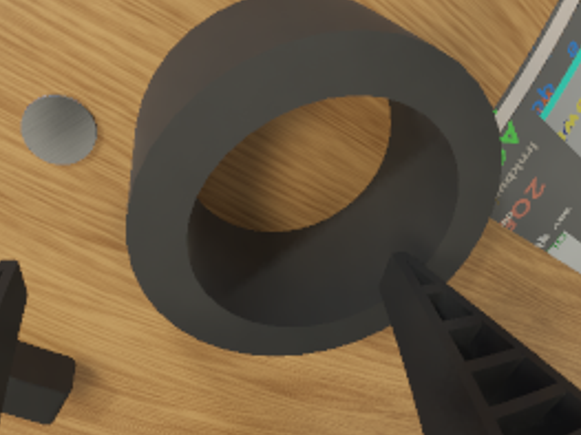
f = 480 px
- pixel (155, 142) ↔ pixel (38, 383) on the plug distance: 15.1 centimetres
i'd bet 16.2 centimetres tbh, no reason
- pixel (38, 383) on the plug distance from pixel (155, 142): 15.1 centimetres
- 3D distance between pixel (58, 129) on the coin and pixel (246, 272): 7.8 centimetres
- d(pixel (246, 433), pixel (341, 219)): 17.5 centimetres
